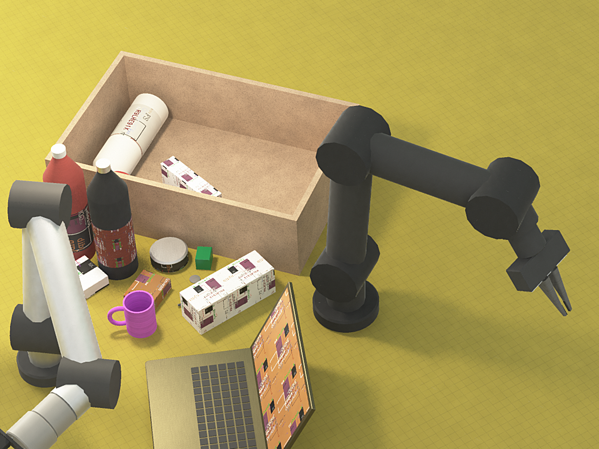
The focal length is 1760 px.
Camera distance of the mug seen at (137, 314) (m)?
Roughly 3.69 m
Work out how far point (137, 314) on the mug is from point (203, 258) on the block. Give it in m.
Roughly 0.24 m
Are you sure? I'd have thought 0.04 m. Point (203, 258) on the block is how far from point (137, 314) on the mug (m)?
Roughly 0.24 m
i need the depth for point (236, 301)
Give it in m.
Roughly 3.76 m
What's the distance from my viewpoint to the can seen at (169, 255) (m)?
Roughly 3.87 m
